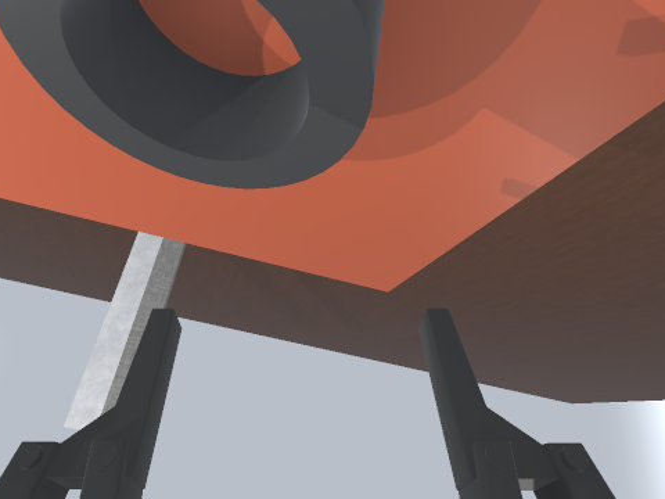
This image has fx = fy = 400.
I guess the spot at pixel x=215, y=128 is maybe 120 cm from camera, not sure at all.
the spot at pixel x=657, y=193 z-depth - 148.8 cm
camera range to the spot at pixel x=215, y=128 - 16.2 cm
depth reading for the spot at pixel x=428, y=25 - 14.8 cm
